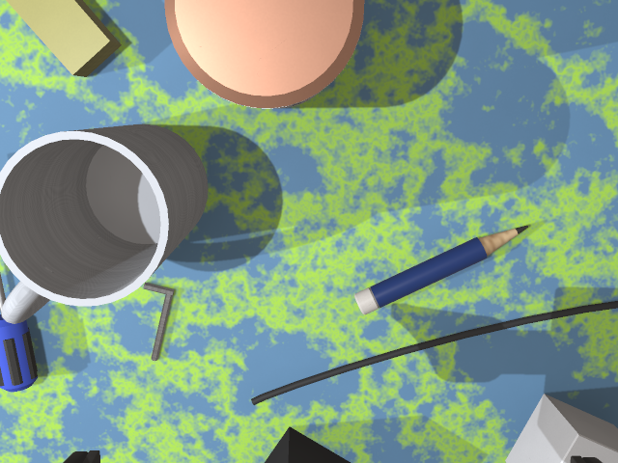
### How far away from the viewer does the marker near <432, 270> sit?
It's about 33.6 cm away.

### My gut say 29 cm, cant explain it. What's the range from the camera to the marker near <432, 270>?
Somewhere near 33.6 cm.

